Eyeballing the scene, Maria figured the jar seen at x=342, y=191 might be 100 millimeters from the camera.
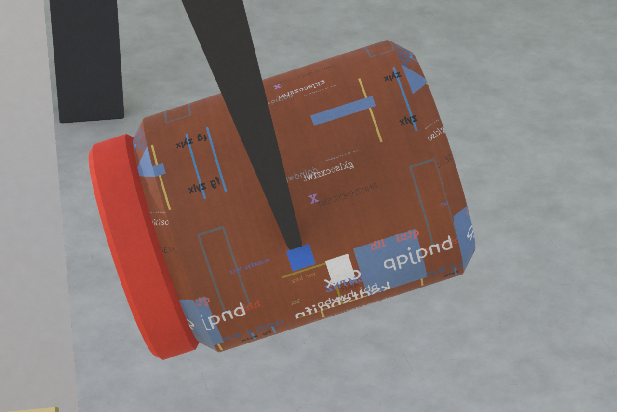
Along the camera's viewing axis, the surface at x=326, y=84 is 569 millimeters out.
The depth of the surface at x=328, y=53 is 3577 millimeters.
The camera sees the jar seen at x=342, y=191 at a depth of 554 millimeters.
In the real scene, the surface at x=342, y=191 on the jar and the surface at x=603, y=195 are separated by 2573 millimeters, point to point.
